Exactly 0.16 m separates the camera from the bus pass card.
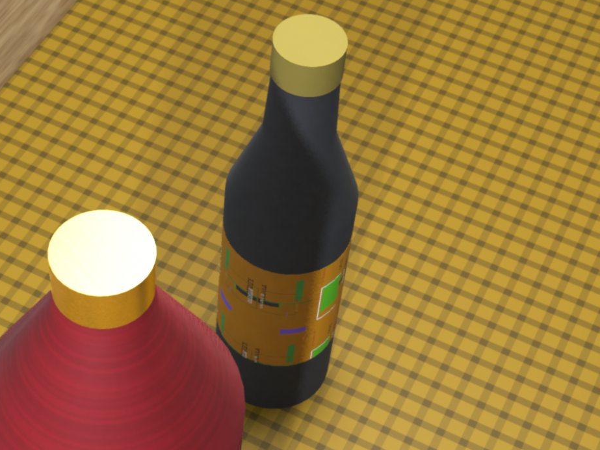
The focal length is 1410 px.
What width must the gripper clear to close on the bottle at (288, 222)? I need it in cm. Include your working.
Distance from the camera ≈ 62.6 cm
Endpoints: (224, 200), (353, 222)
Size in pixels = √((353 − 224)² + (222 − 200)²) = 131 px
Real size = distance from the camera × size in pixels ÷ focal length = 62.6 × 131 ÷ 1410 = 5.8 cm
